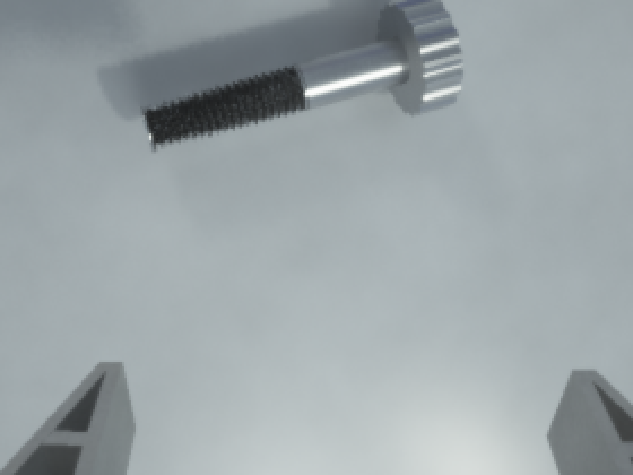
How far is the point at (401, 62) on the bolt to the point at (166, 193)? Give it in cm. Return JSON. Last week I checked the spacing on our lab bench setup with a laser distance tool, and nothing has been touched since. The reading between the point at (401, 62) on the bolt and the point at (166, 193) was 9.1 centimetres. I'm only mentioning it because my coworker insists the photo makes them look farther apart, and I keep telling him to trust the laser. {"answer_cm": 9.1}
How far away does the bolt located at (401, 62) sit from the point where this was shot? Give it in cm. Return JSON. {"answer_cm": 21.5}
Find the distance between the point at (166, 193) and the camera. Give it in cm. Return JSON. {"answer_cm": 22.9}
